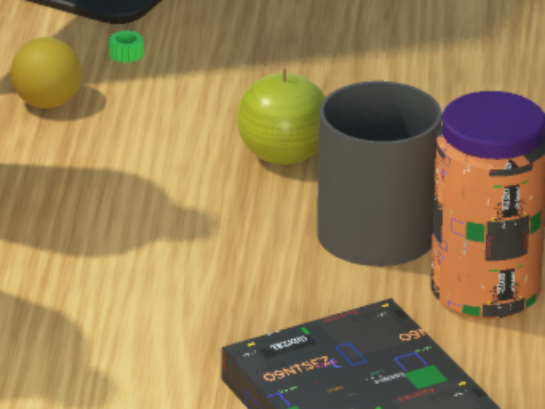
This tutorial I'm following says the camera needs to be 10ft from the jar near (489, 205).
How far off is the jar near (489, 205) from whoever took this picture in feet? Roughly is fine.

The camera is separated from the jar near (489, 205) by 8ft.

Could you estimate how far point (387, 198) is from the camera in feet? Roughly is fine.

The range from the camera to point (387, 198) is 8ft.

